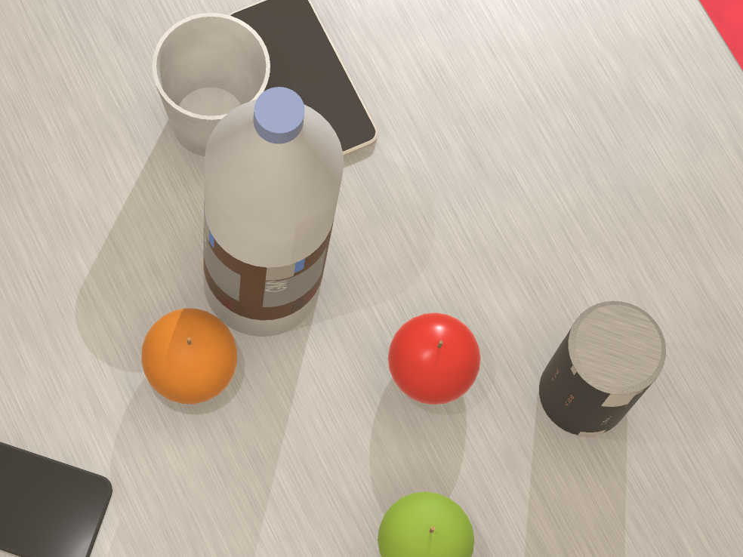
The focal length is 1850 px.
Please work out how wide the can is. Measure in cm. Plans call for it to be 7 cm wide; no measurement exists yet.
6.3 cm
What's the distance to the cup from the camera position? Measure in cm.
141.7 cm
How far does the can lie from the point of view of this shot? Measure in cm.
123.8 cm
